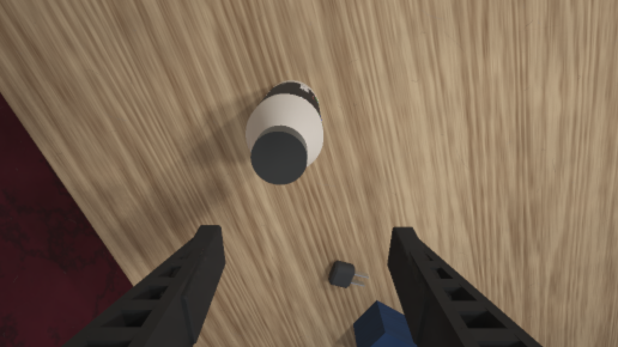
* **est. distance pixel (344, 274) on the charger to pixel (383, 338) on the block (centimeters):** 8
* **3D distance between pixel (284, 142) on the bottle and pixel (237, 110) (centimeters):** 15
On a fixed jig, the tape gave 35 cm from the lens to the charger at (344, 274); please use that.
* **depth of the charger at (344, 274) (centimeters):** 35
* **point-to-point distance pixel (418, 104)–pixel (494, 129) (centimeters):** 8
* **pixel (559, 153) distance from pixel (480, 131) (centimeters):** 9
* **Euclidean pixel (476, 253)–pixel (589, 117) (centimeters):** 18
